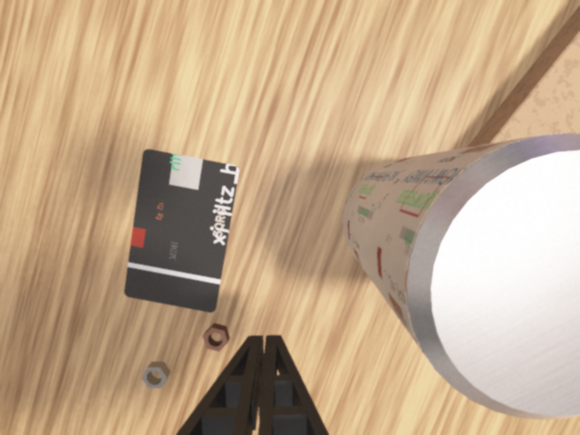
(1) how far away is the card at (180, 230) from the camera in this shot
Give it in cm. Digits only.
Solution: 19.8
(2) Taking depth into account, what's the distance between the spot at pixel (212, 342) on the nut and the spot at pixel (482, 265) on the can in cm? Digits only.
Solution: 16.6
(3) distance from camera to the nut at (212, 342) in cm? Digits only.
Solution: 20.3
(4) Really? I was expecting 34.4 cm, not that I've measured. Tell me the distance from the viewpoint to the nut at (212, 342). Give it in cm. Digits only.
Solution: 20.3
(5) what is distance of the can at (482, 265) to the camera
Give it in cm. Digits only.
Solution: 7.4
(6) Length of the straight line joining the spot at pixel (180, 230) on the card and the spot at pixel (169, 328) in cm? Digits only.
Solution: 5.9
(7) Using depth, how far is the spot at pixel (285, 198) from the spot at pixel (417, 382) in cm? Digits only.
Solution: 13.4
